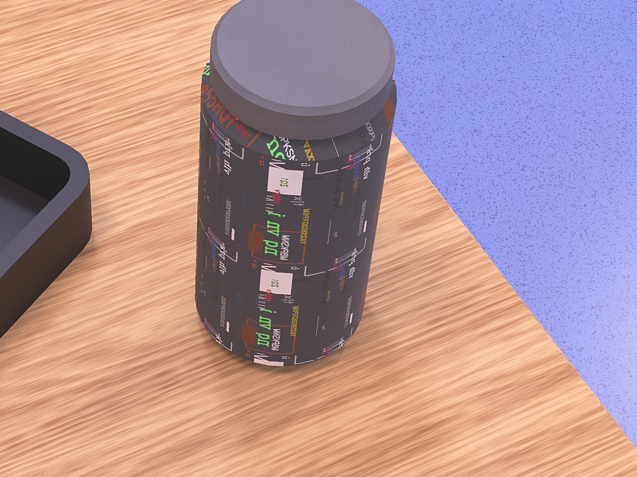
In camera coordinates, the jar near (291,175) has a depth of 52.7 cm.
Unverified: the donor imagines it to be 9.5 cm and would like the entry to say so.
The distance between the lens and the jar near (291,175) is 52.7 cm.
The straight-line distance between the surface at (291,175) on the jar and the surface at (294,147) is 1.1 cm.
